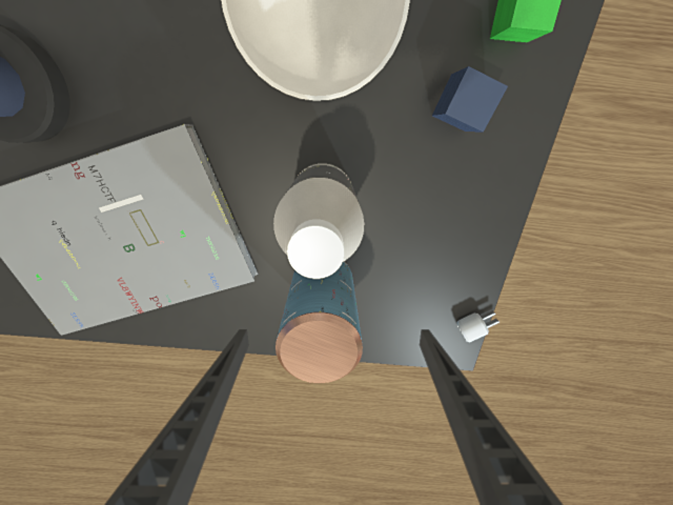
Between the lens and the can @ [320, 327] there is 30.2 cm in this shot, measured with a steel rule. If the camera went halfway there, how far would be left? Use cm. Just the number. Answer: 15.1
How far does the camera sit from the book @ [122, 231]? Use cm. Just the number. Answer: 41.1
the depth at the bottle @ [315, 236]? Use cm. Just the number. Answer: 21.9
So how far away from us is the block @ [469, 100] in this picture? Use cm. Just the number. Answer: 33.5
